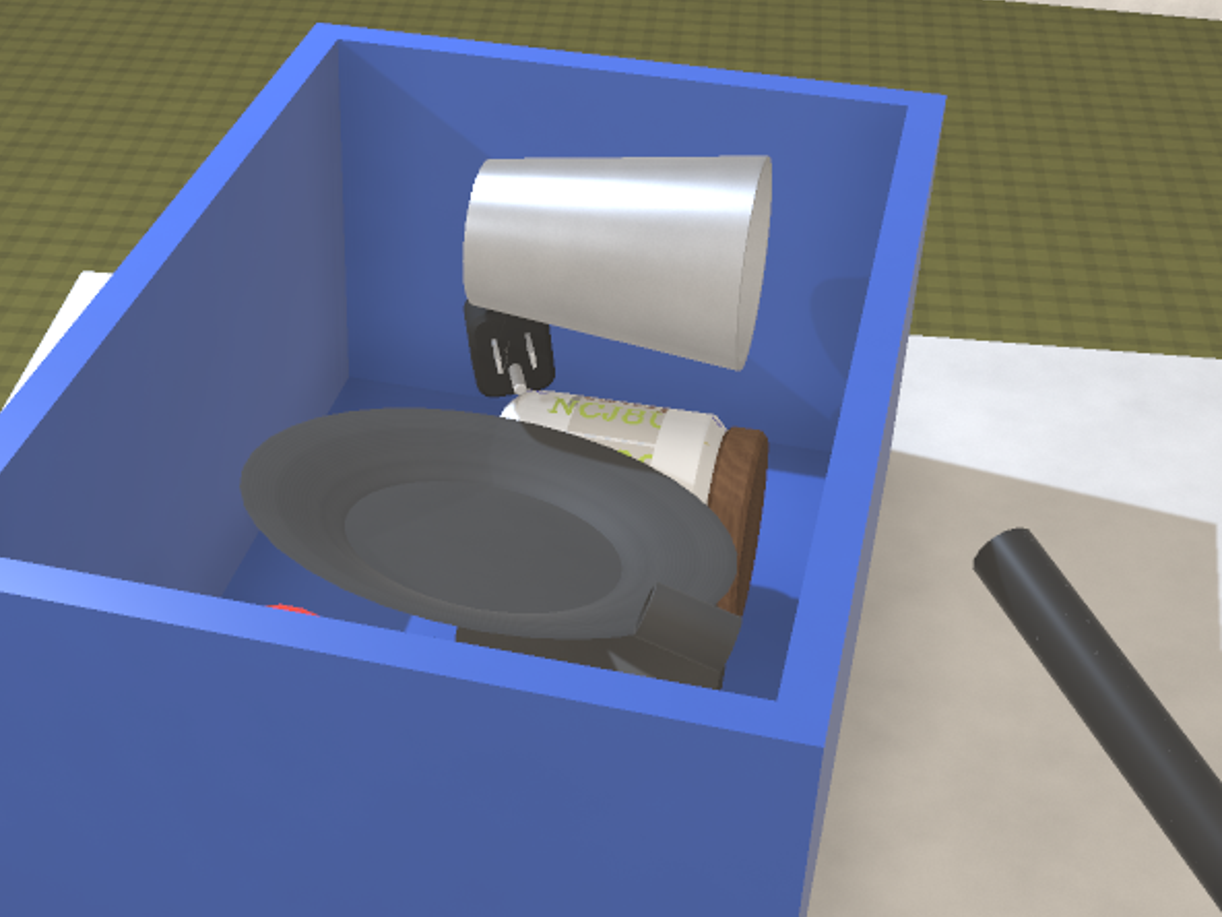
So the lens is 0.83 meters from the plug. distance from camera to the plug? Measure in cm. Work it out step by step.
Distance ~ 83.0 cm (as stated)
No estimate is needed, so the answer is 83.0 cm.
